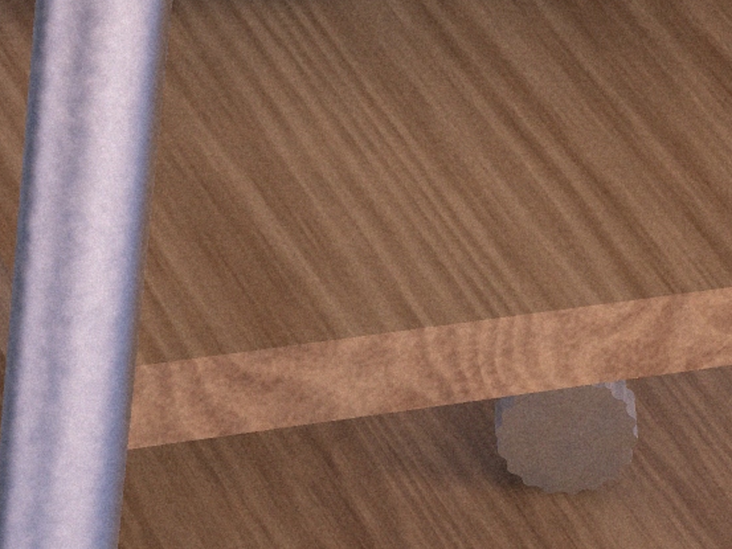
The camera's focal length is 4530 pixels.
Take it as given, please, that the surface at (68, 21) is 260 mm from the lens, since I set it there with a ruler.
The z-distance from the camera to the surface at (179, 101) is 306 mm.
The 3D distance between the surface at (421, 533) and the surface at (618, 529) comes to 23 mm.
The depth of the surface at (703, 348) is 296 mm.
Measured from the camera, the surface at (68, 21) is 260 mm away.
